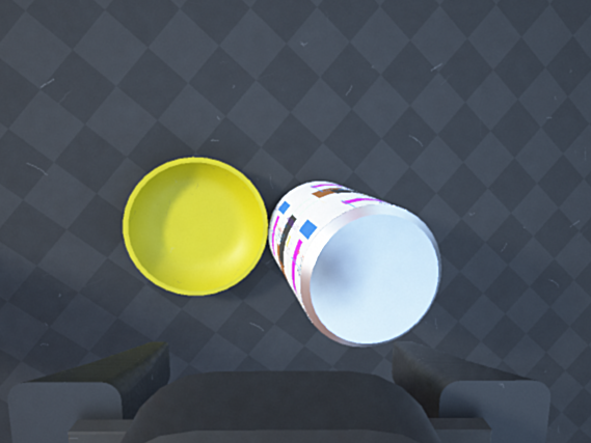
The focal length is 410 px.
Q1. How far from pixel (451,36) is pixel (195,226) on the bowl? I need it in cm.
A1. Roughly 22.6 centimetres

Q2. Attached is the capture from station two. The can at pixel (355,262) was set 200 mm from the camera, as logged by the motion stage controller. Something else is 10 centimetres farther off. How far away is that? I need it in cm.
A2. 30 centimetres

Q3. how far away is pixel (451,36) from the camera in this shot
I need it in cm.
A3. Roughly 30.4 centimetres

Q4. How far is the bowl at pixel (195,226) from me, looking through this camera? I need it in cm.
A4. Roughly 28.8 centimetres

